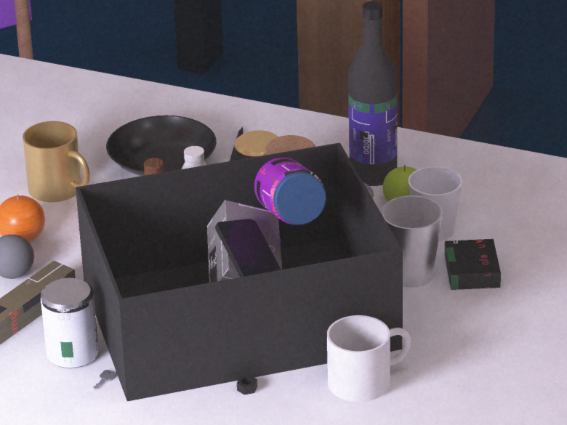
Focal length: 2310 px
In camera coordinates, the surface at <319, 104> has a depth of 5.09 meters.
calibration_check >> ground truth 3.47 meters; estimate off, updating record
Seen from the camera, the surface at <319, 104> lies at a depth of 3.47 meters.
